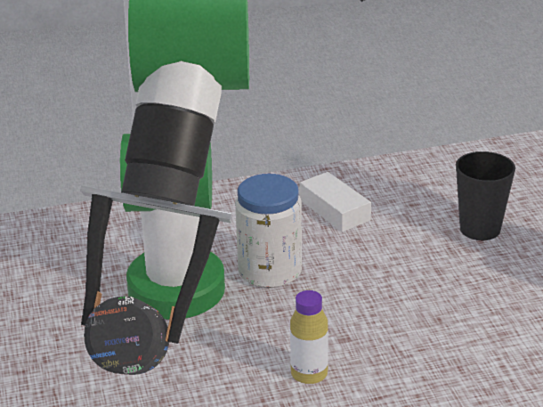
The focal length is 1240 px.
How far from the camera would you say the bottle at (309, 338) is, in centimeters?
~139 cm.

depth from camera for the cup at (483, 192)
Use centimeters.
~161 cm.

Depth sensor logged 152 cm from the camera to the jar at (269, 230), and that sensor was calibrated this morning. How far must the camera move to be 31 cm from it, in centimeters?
121 cm.

